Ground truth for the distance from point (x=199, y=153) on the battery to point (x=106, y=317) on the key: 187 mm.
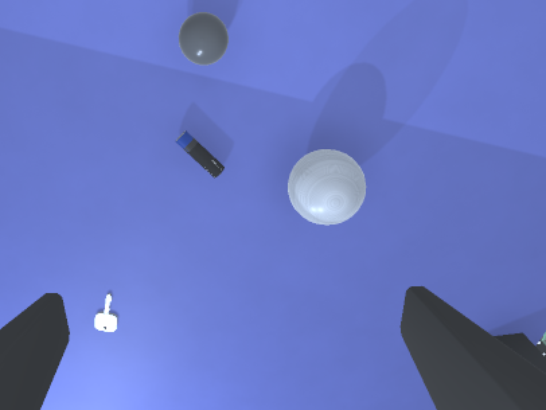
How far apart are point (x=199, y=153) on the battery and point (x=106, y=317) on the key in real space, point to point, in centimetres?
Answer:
18.7 centimetres.
